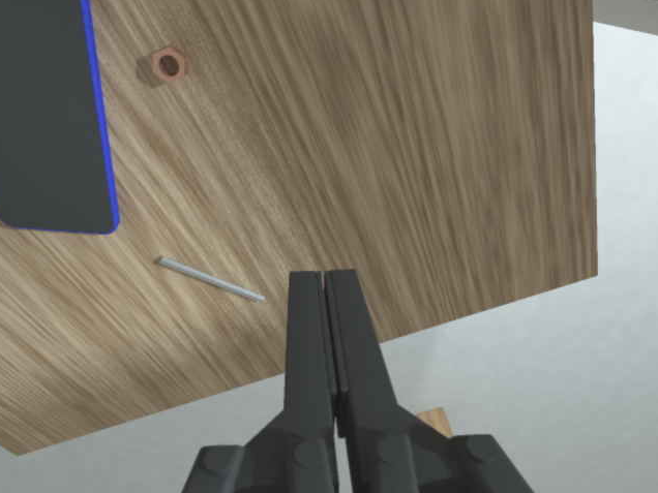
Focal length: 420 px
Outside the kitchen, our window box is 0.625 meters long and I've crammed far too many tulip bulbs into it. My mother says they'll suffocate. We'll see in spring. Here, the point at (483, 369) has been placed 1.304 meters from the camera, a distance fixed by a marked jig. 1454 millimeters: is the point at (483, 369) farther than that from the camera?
No

